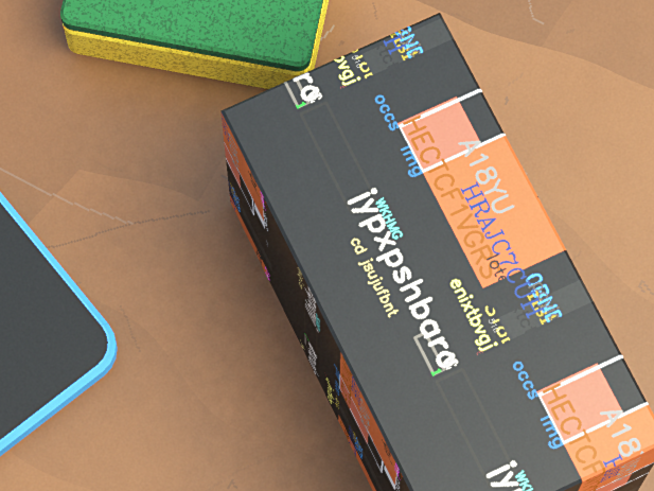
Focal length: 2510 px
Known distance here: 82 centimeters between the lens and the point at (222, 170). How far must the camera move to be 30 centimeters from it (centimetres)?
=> That comes to 52 centimeters.
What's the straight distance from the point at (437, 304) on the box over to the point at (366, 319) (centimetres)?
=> I get 2.1 centimeters.
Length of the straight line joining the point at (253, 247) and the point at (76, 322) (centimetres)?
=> I get 6.2 centimeters.
